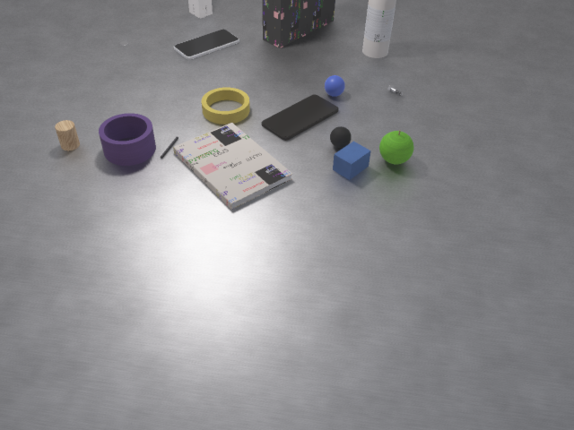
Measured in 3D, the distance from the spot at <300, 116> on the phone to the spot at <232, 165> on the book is 20.1 cm.
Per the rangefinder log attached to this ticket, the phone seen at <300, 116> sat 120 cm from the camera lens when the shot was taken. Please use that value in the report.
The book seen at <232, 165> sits 107.5 cm from the camera.
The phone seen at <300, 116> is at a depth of 120 cm.
